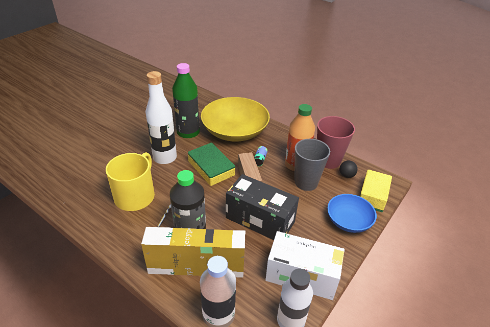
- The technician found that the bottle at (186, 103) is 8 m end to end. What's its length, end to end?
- I think there's been a mix-up: it looks like 8 in, not 8 m.
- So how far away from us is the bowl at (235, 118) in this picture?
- 44.4 in, roughly.
